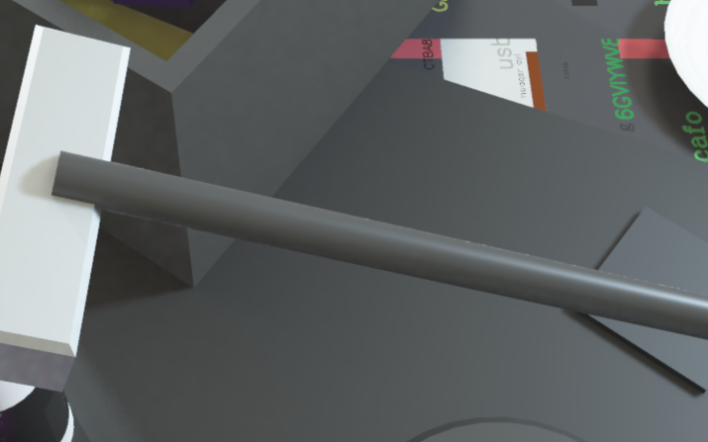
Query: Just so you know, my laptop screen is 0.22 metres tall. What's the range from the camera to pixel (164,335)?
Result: 0.63 metres
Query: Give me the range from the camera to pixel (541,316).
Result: 0.65 metres
